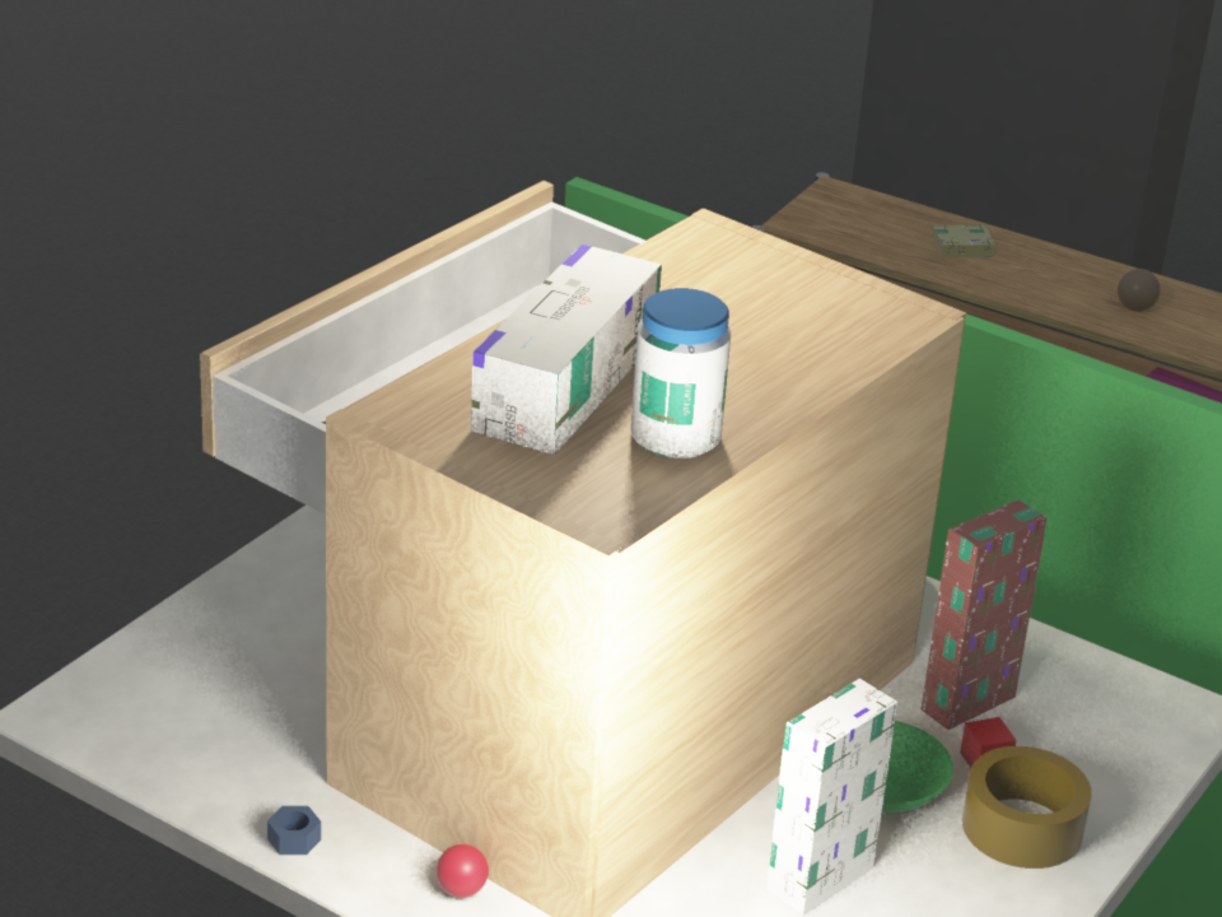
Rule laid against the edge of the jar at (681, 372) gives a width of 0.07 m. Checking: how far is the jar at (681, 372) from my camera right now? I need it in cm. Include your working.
Actual size = 7.0 cm (given)
Opposite edges: (636, 369), (726, 376)
Size in the image = √((726 - 636)² + (376 - 369)²) = 90 px
Focal length ≈ 2540 px
Depth = focal length × actual size / size in the image = 2540 × 7.0 / 90 = 197.6 cm
